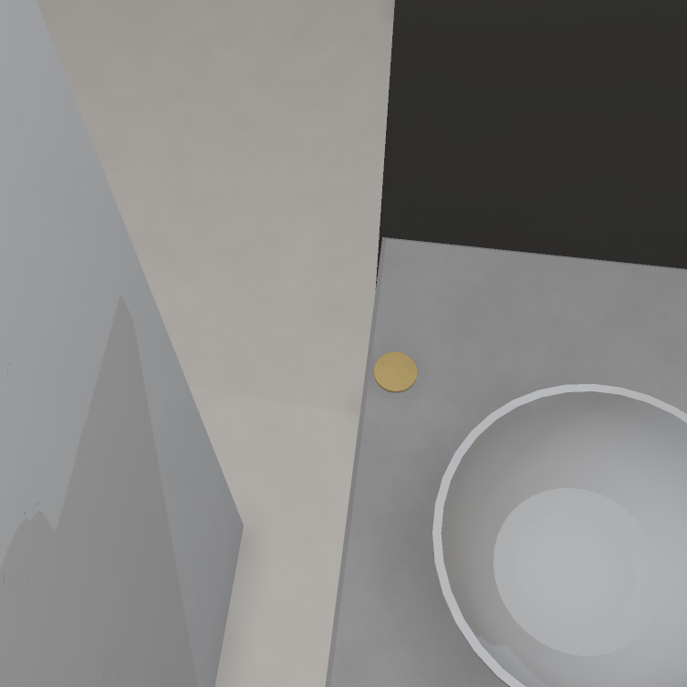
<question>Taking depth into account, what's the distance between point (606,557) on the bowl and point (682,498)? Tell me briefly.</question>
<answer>I get 37 millimetres.</answer>
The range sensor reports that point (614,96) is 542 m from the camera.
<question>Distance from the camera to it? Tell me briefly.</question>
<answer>542 m can't be right. It looks like about 542 millimetres.</answer>
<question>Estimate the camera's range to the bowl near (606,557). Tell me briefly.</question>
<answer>The camera is 350 millimetres from the bowl near (606,557).</answer>
